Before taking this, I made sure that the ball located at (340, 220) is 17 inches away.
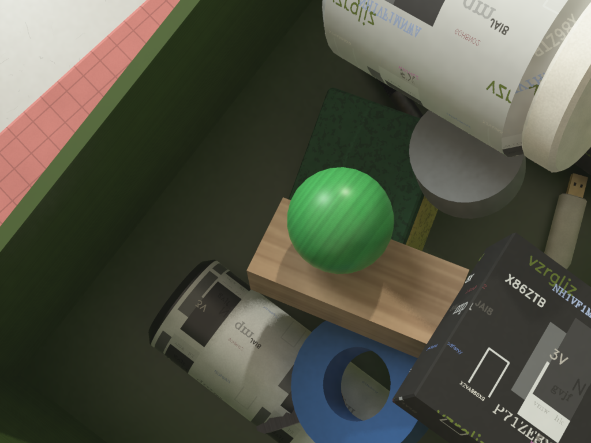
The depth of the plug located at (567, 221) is 23 inches.
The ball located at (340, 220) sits 17 inches from the camera.
